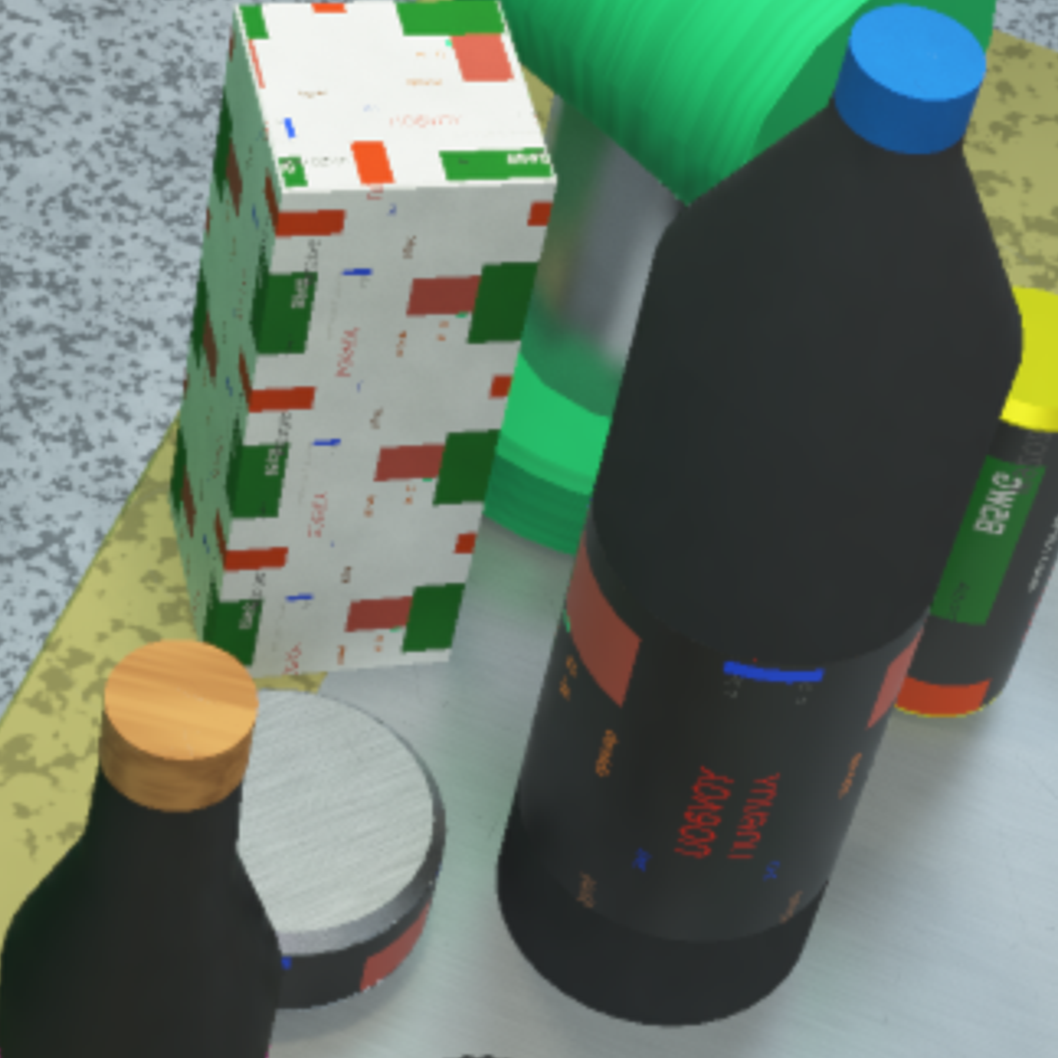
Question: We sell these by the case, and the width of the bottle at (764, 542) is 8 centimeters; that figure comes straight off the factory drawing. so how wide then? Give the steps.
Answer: Real size ≈ 8.0 cm (from the question)
So the width is 8.0 cm.
